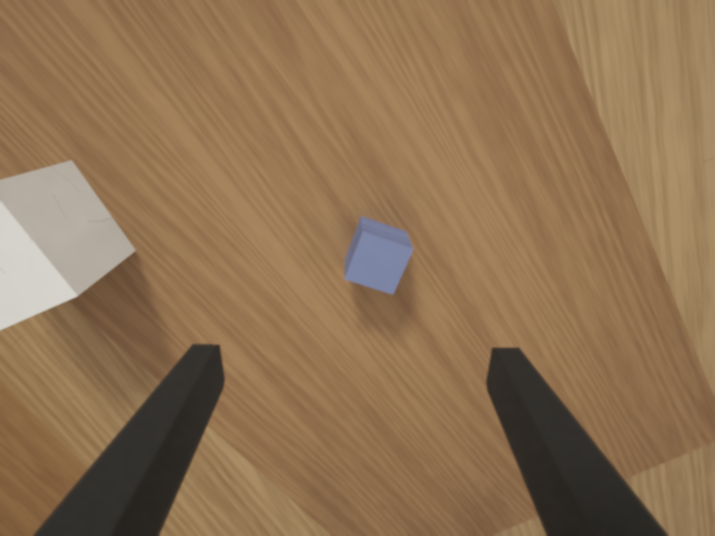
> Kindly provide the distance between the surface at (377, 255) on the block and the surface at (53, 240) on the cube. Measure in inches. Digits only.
3.9
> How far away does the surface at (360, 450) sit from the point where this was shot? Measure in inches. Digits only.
8
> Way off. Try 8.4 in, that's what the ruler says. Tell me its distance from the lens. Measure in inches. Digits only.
8.4
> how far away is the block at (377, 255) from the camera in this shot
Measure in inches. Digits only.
5.8
